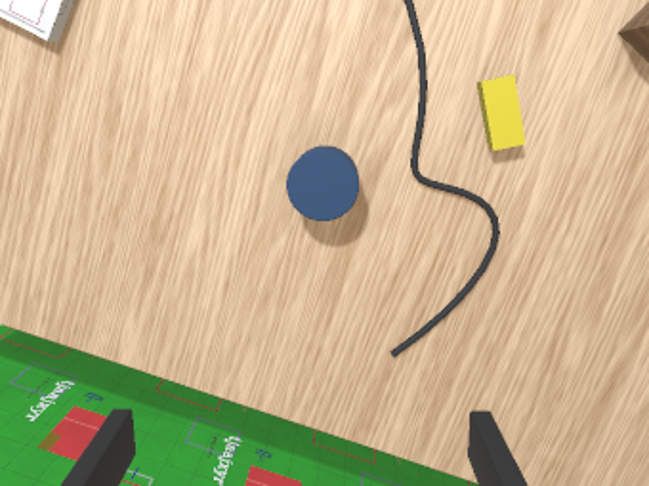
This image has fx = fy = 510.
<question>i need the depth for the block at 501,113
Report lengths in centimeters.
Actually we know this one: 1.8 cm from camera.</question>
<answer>That 1.8 cm doesn't fit this picture. I'd estimate 38.4 cm.</answer>
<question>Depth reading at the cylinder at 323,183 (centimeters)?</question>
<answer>Approx. 38.6 cm</answer>
